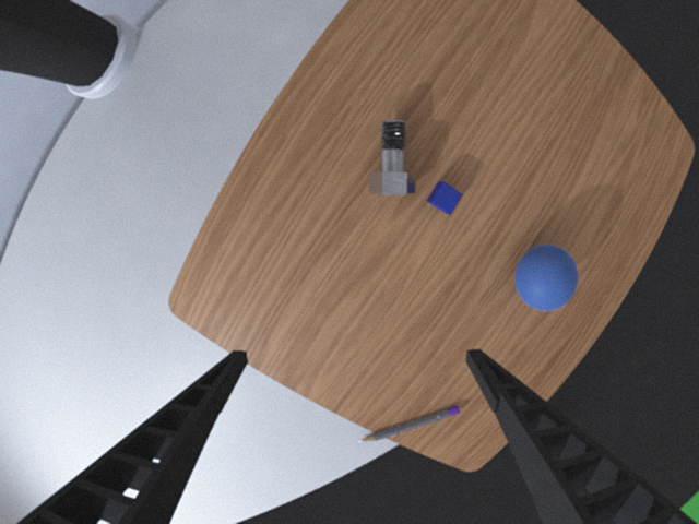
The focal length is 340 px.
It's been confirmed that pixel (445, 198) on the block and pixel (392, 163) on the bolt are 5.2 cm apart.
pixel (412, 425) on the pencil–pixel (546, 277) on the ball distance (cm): 20.6
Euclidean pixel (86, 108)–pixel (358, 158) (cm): 30.5
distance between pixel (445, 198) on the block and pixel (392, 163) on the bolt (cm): 5.2
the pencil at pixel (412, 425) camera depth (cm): 33.5
